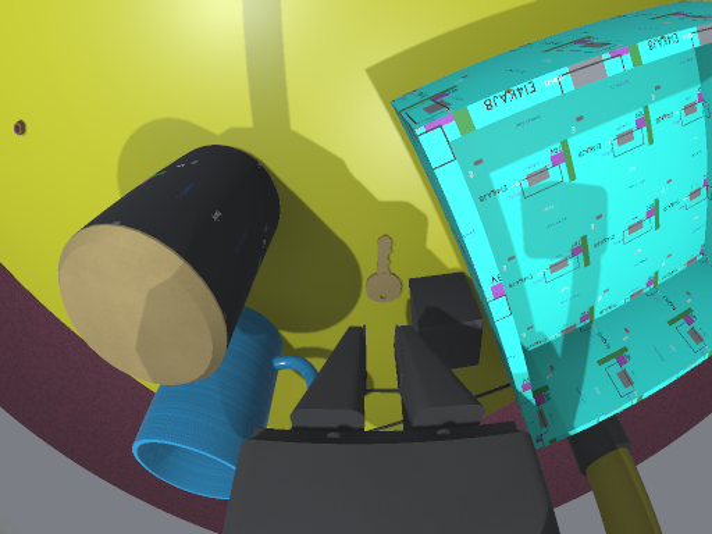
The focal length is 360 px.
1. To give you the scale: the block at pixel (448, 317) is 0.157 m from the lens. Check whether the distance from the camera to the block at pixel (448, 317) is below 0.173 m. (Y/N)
Y
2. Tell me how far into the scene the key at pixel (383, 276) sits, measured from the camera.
The depth is 0.185 m.
